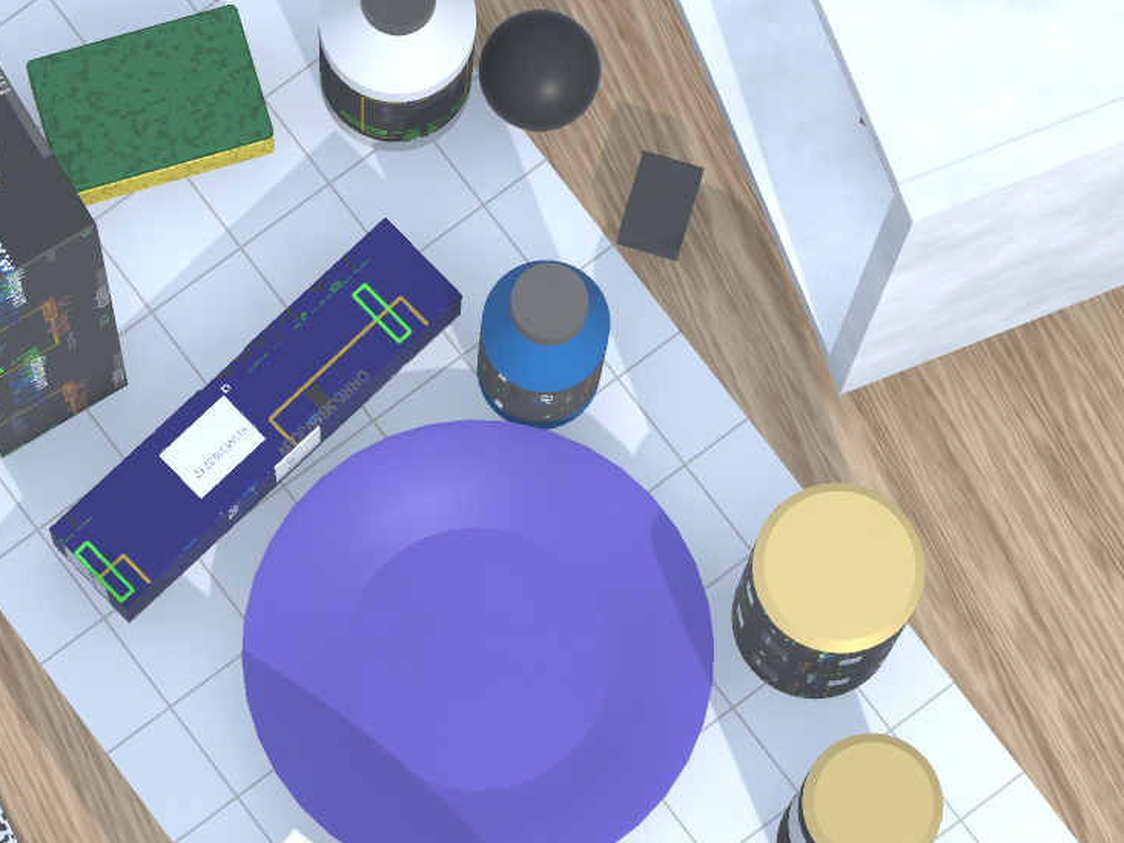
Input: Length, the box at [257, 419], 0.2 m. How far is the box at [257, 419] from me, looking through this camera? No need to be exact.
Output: About 2.3 m.
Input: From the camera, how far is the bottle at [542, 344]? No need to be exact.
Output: About 2.2 m.
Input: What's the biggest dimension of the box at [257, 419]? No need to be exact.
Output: 0.2 m.
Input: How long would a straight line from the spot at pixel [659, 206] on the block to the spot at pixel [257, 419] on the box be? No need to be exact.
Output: About 0.2 m.
